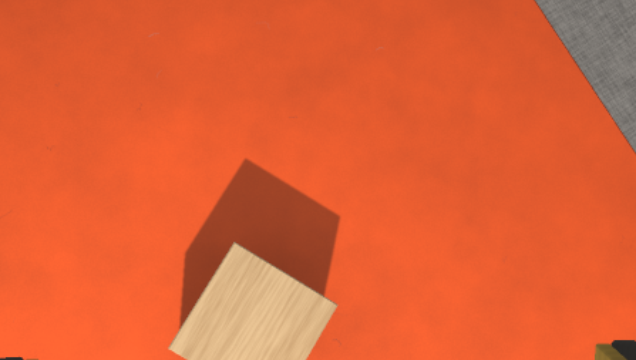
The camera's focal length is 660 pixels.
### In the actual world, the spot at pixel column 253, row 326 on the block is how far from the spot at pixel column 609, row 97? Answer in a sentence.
Going straight from the spot at pixel column 253, row 326 on the block to the spot at pixel column 609, row 97 covers 110 centimeters.

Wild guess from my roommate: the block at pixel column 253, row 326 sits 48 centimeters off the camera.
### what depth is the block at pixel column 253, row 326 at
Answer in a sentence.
The distance from the camera to the block at pixel column 253, row 326 is 28 centimeters.

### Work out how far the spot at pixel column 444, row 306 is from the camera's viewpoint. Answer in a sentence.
The depth of the spot at pixel column 444, row 306 is 35 centimeters.

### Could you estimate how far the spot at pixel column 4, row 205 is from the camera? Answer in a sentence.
The spot at pixel column 4, row 205 sits 33 centimeters from the camera.

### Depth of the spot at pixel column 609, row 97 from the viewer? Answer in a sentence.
The spot at pixel column 609, row 97 has a depth from the camera of 121 centimeters.

